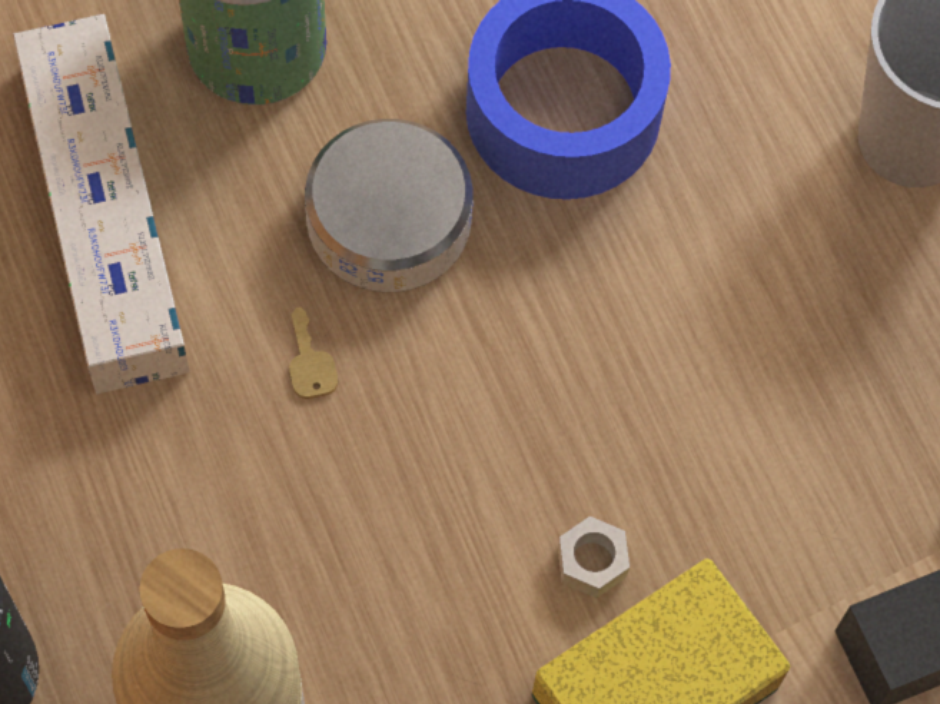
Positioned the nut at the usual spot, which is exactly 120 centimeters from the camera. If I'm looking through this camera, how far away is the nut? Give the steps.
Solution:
Distance ≈ 120.0 cm (from the question)
There's nothing to calculate: the depth is 120.0 cm.
